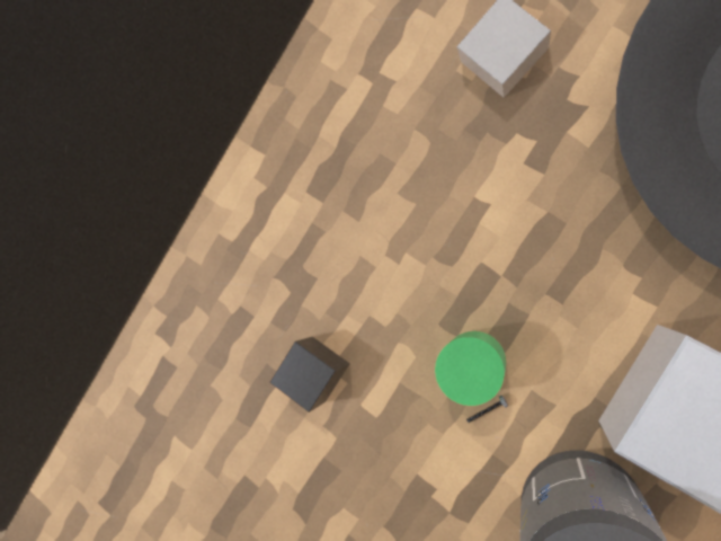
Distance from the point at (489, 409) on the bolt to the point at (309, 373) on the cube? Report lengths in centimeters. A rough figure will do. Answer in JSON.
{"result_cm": 10}
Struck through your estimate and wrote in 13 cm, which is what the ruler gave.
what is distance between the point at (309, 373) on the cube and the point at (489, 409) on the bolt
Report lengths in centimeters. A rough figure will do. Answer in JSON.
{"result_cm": 13}
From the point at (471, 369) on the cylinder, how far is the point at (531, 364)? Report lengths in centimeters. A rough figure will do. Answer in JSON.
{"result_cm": 6}
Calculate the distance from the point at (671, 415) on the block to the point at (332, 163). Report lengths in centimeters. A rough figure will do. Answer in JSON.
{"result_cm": 28}
